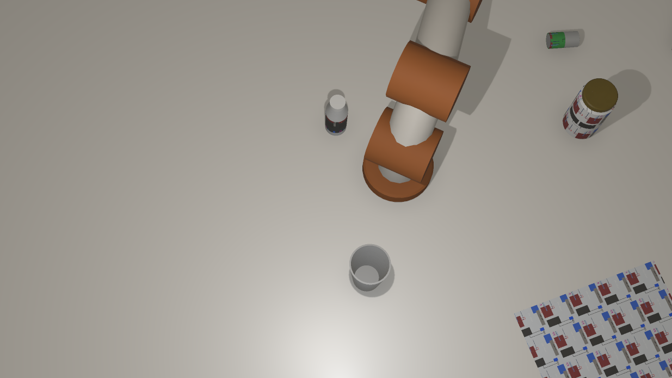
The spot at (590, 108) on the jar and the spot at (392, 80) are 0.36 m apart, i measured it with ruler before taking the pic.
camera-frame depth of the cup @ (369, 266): 1.54 m.
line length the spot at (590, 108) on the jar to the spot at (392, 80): 0.36 m.
